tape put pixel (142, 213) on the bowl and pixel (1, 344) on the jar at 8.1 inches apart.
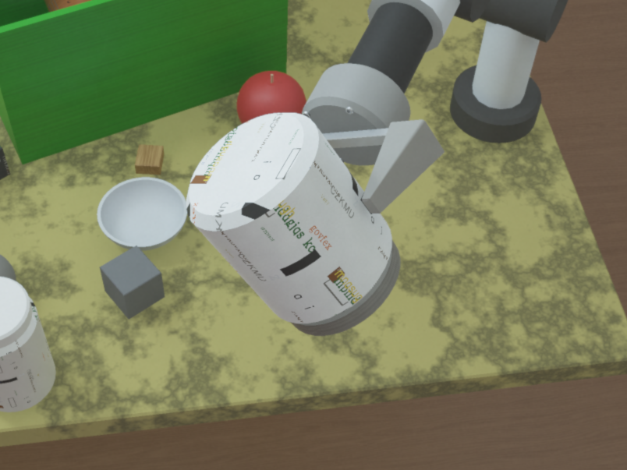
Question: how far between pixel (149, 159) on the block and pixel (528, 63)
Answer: 12.8 inches

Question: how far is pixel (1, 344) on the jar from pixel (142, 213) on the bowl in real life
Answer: 8.1 inches

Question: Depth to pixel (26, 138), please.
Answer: 32.7 inches

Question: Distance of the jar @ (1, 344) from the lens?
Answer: 25.3 inches

